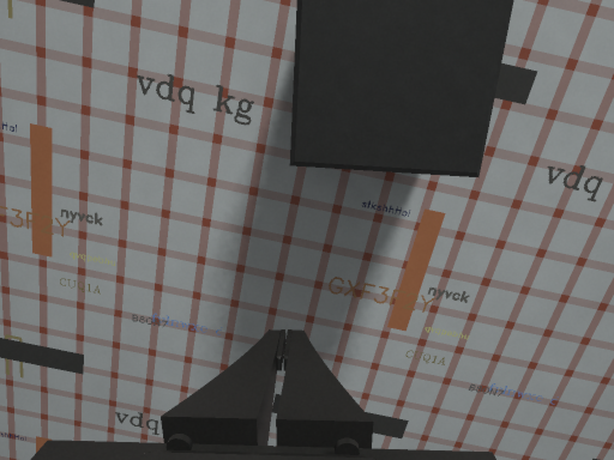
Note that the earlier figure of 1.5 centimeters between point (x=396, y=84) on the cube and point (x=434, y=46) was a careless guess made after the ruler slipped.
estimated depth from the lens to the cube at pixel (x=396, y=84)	7.8 centimeters
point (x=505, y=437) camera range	16.2 centimeters
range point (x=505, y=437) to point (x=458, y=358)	5.1 centimeters
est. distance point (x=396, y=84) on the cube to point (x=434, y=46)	1.1 centimeters
